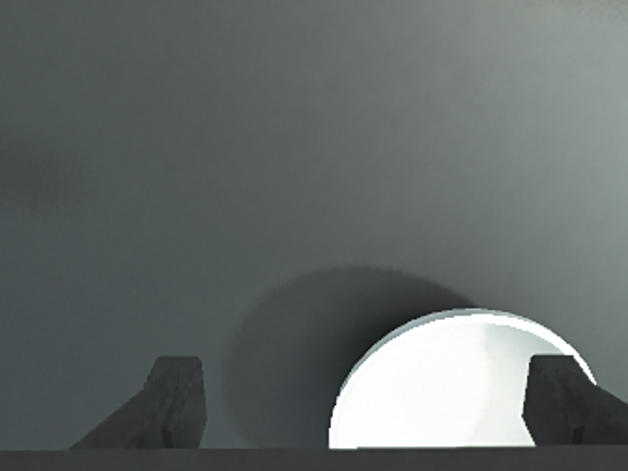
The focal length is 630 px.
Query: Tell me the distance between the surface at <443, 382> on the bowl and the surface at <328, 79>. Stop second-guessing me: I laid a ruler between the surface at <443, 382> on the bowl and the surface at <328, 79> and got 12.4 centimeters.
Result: 12.4 centimeters
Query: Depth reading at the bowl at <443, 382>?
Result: 24.5 centimeters from the camera.
